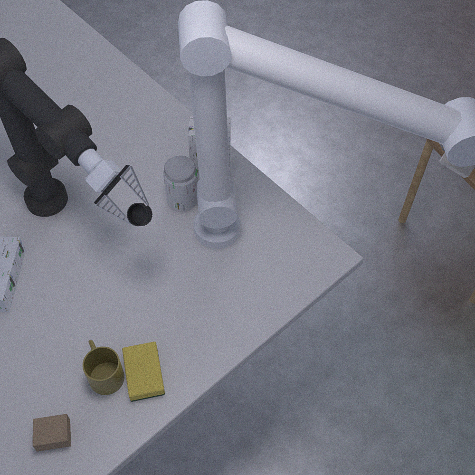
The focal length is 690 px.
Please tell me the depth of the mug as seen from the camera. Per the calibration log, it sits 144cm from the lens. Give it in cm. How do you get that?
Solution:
Depth ≈ 144.0 cm (as stated)
No estimate is needed, so the answer is 144.0 cm.
